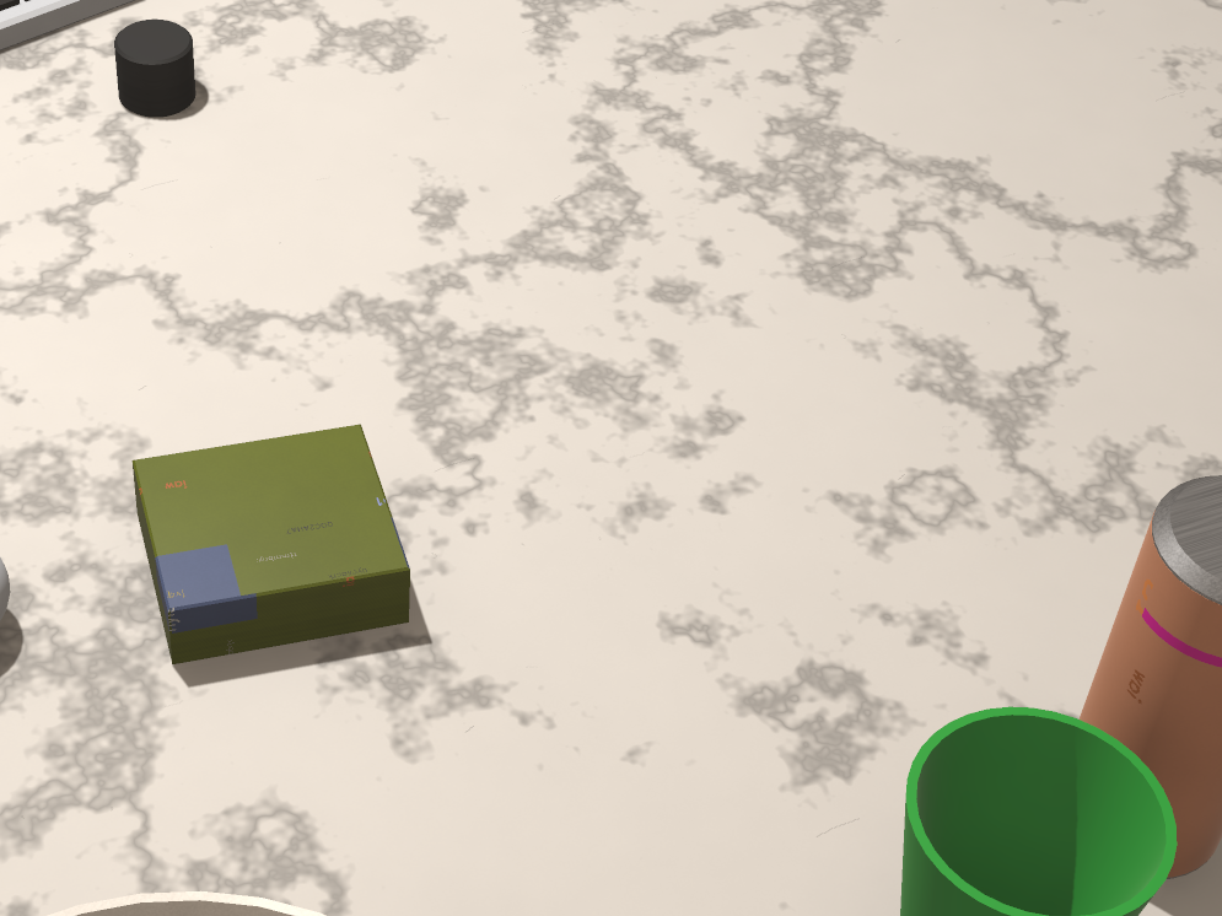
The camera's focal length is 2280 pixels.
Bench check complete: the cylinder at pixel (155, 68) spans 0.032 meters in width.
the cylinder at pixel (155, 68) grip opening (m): 0.032
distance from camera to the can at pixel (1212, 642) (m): 0.637
